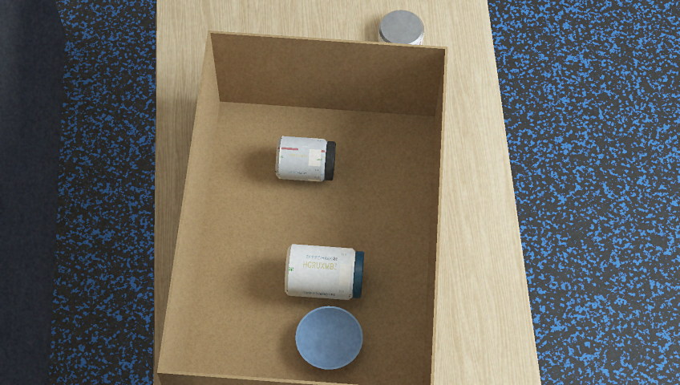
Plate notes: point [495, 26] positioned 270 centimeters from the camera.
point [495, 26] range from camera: 270 centimeters.
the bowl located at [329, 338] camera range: 168 centimeters.
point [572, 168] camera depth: 254 centimeters.
